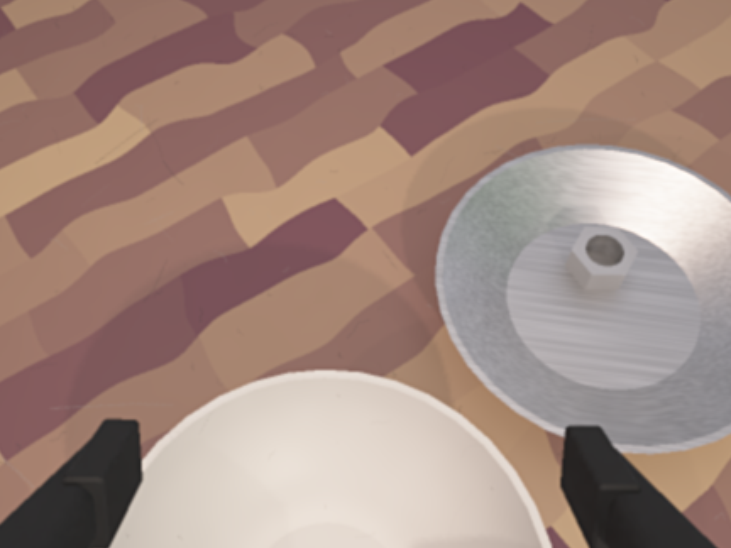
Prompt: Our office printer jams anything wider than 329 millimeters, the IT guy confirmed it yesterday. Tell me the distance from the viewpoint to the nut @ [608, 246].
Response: ~366 millimeters

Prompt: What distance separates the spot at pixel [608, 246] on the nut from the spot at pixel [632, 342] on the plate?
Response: ~47 millimeters

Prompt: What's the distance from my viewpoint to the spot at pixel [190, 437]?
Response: ~287 millimeters

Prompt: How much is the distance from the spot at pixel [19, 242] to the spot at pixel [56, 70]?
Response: ~115 millimeters

